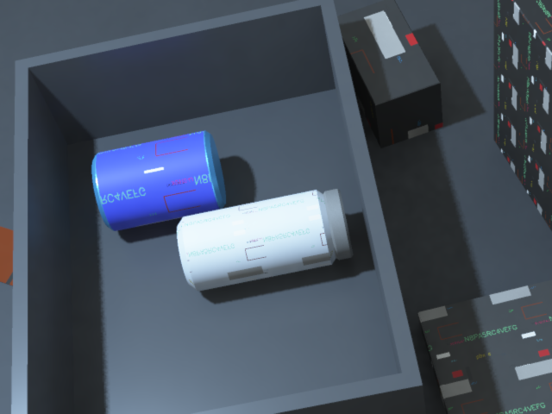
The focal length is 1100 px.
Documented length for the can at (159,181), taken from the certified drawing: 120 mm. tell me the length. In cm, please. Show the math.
Physical size = 12.0 cm, as given
Answer: 12.0 cm
